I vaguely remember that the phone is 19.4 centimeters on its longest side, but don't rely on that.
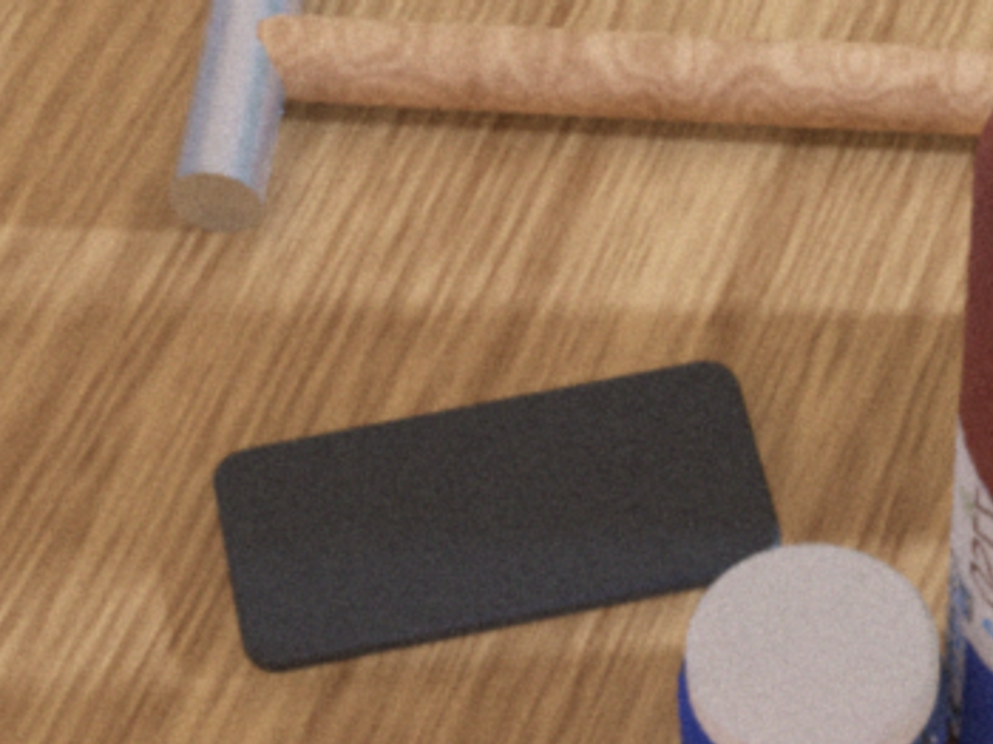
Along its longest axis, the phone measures 14.5 centimeters.
